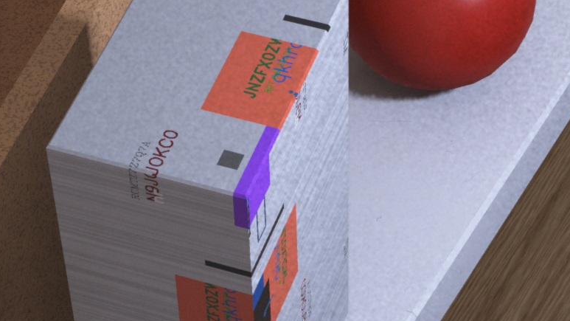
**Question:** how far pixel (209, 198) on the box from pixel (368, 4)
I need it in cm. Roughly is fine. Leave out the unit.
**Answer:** 22

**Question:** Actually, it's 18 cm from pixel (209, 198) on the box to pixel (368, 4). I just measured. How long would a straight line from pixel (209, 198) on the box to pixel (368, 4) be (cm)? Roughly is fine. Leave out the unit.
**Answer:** 18

